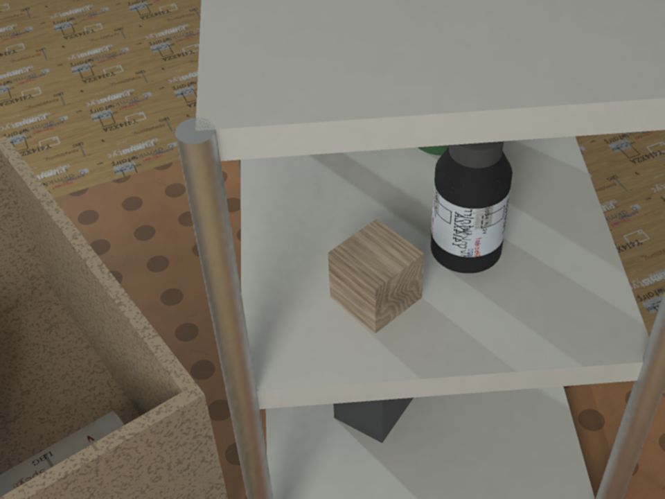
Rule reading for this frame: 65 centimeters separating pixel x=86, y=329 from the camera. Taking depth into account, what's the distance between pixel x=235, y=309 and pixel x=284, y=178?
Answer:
I get 16.1 centimeters.
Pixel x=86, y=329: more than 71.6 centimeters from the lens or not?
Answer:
No.
